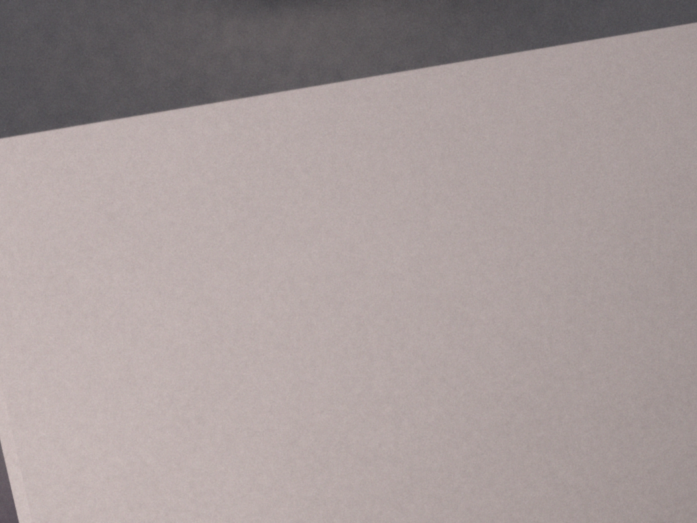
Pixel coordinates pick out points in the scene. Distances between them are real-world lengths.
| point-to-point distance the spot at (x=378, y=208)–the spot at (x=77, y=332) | 11 centimetres |
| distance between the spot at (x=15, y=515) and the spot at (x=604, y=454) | 73 centimetres |
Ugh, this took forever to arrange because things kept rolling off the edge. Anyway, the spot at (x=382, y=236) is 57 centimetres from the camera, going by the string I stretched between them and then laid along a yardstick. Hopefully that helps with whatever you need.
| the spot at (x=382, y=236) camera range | 57 centimetres |
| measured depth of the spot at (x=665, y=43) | 55 centimetres |
